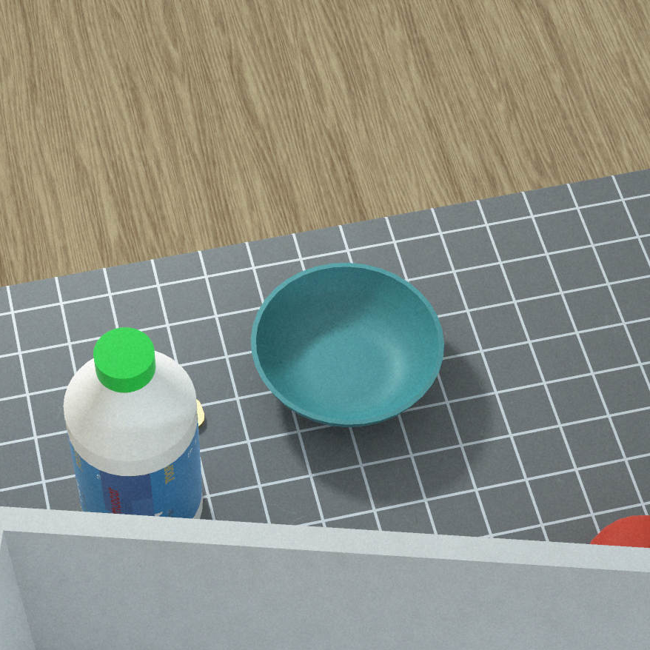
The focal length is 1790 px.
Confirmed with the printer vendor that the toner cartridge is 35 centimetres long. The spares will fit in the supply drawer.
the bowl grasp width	11.1 centimetres
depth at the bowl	106.2 centimetres
